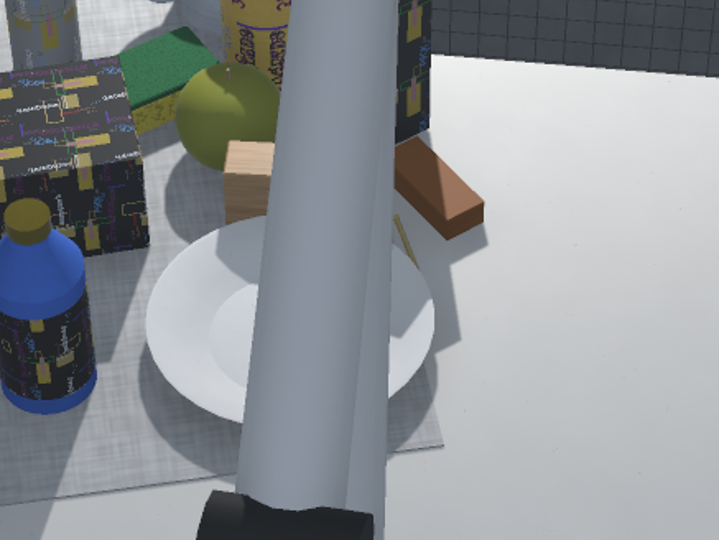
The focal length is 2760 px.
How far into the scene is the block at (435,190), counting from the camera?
78.8 inches

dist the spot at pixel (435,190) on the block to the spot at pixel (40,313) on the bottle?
13.3 inches

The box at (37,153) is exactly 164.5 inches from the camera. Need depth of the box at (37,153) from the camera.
164.5 inches

